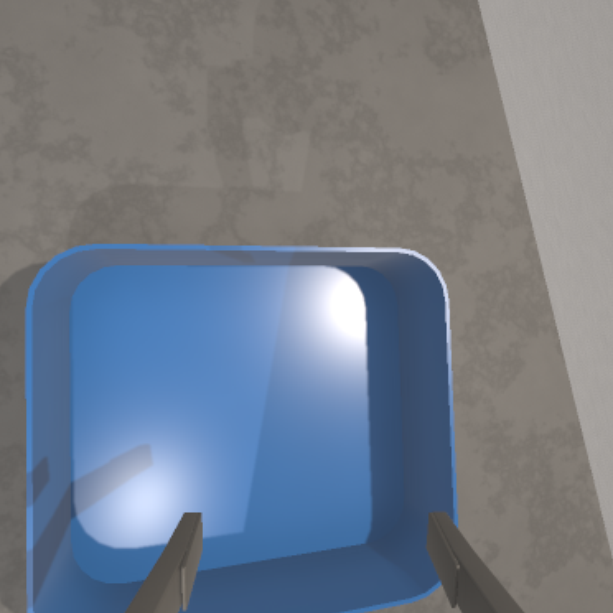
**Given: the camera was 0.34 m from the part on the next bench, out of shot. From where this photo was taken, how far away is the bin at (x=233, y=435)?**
~0.313 m.

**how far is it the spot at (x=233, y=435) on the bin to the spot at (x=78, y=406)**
~0.107 m.

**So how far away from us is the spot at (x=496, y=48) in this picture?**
~1.4 m.

